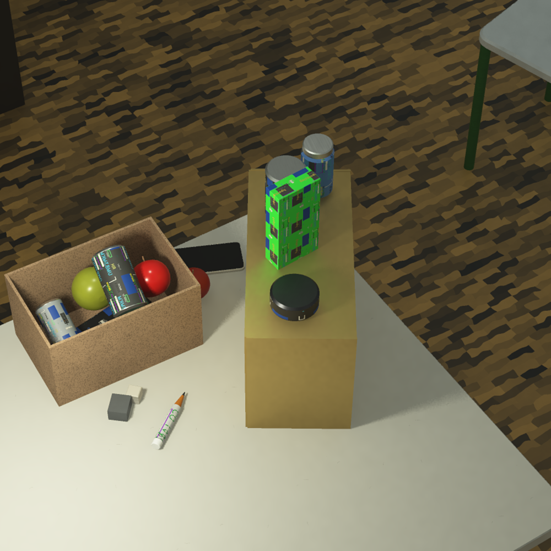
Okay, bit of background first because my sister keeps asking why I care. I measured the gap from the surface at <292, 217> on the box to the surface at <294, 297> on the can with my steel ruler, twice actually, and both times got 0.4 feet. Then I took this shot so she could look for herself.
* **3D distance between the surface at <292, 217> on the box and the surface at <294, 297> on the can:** 0.4 feet
